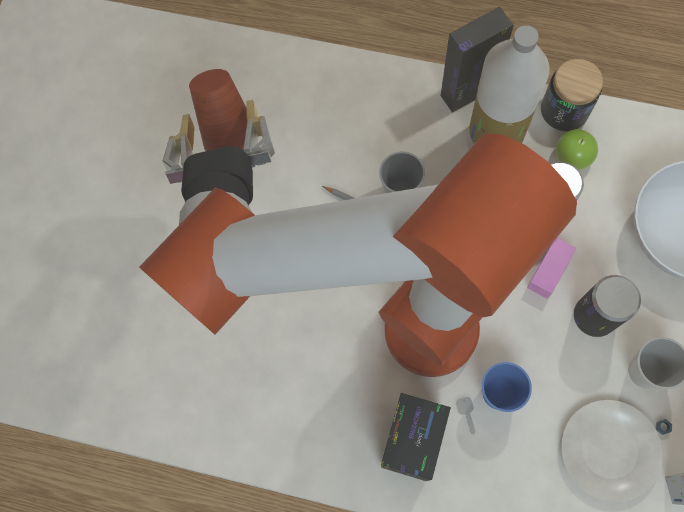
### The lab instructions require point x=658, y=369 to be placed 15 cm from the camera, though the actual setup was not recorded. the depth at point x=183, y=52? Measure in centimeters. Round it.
about 137 cm

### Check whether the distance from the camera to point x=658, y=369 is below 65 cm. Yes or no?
no

